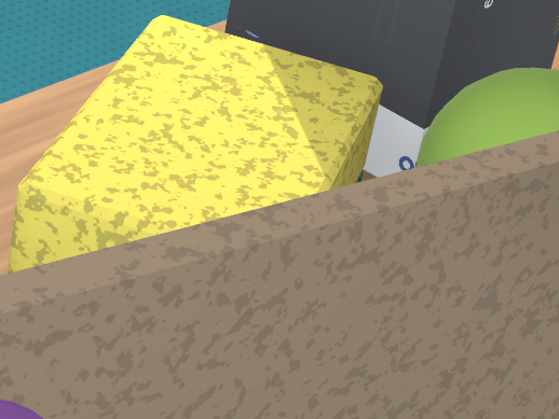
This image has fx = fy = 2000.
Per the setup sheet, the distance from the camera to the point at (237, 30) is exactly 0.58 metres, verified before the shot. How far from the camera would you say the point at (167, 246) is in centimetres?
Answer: 31.3 centimeters
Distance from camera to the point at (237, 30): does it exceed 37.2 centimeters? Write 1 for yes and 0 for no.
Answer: 1
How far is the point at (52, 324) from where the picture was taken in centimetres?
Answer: 29.9 centimeters
